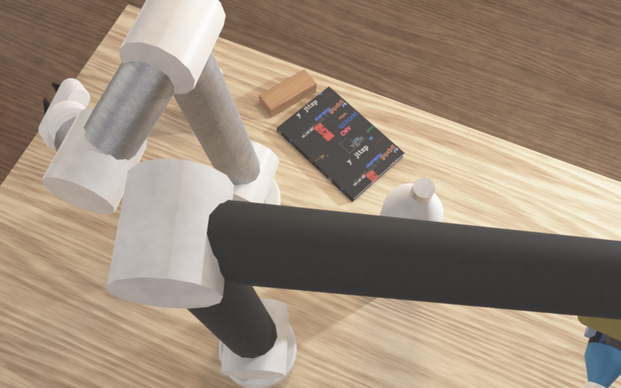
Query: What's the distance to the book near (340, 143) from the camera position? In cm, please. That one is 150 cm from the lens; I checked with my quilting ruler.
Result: It's 150 cm away.
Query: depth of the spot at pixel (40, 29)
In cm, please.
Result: It's 277.7 cm away.
